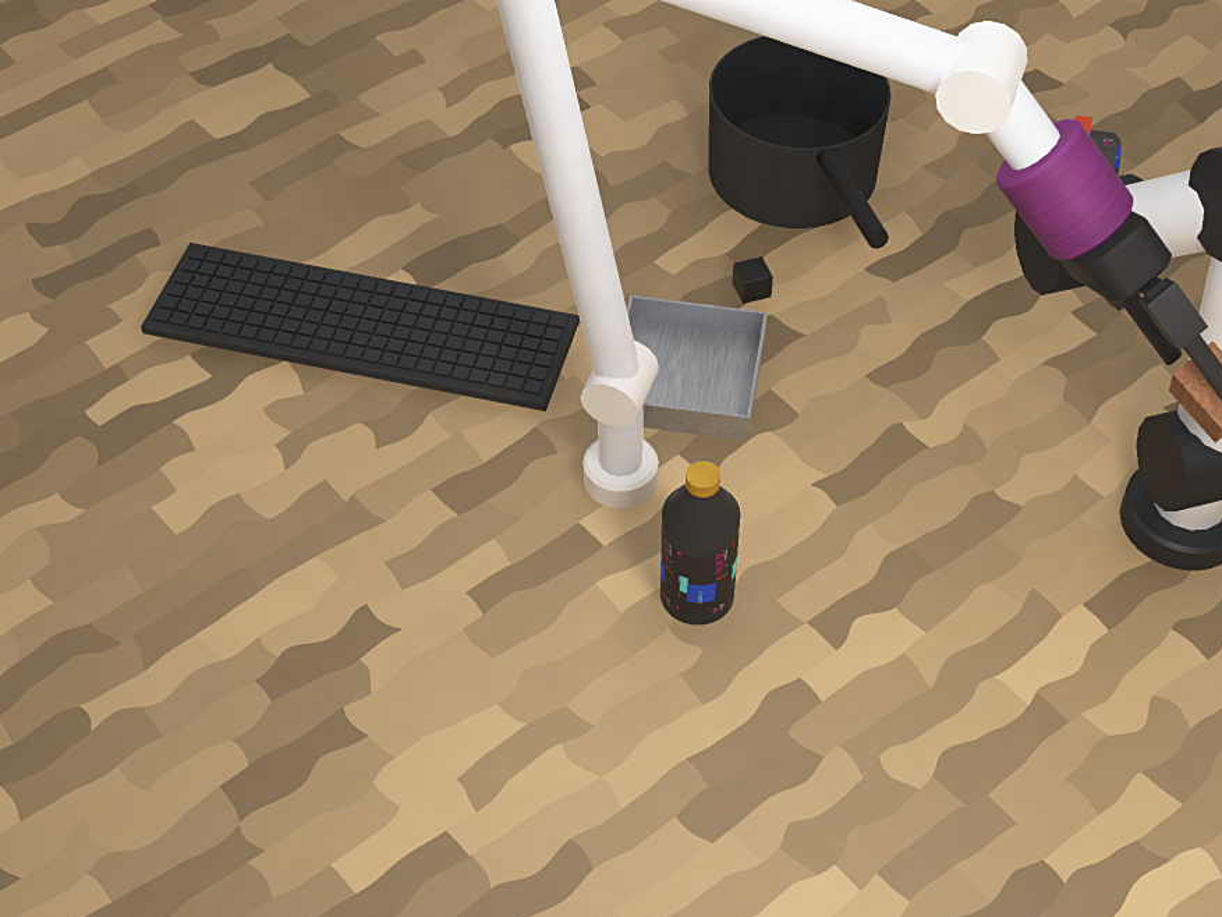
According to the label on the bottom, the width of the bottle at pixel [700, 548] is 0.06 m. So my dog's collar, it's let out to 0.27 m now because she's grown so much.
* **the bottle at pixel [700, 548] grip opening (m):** 0.06
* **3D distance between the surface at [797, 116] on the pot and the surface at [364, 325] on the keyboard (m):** 0.53
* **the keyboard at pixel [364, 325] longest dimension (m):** 0.39
